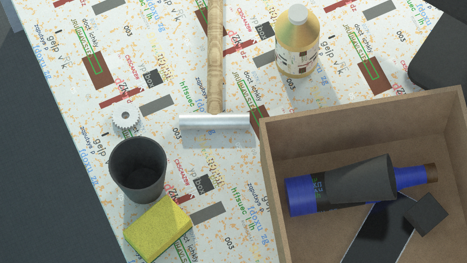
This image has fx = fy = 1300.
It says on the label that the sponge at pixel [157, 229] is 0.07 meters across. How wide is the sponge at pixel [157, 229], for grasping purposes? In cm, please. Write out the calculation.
Physical size ~ 7.0 cm, as given
No estimate is needed, so the answer is 7.0 cm.
